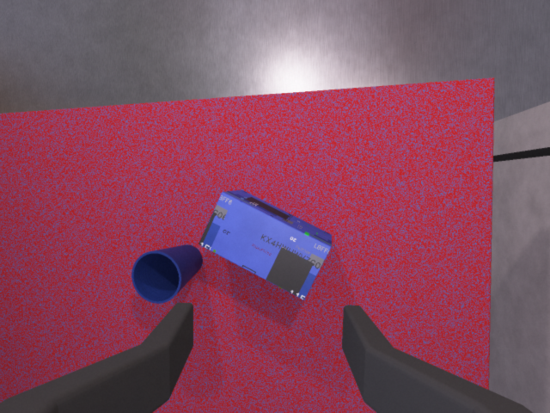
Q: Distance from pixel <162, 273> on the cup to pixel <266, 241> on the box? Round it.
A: Around 0.19 meters.
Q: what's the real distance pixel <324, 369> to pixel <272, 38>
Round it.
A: My estimate is 1.16 meters.
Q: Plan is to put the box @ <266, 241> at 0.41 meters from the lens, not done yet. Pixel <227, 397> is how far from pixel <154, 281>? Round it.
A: The distance is about 0.24 meters.
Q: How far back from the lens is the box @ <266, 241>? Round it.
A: 0.42 meters from the camera.
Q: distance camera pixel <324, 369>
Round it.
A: I'd estimate 0.52 meters.
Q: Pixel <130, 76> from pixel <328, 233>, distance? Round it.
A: They're about 1.24 meters apart.
